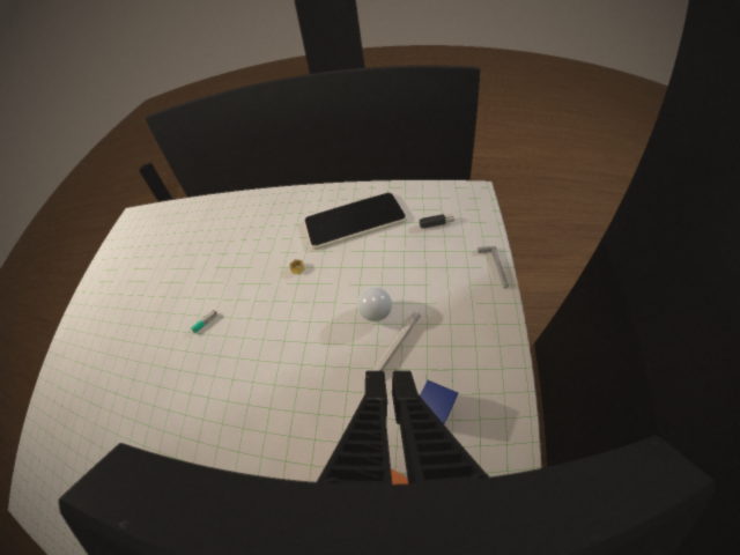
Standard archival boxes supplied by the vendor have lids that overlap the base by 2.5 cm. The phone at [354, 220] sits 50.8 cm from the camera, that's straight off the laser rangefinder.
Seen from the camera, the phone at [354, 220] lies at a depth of 50.8 cm.
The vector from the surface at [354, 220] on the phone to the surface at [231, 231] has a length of 22.4 cm.
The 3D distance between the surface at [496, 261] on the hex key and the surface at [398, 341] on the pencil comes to 18.3 cm.
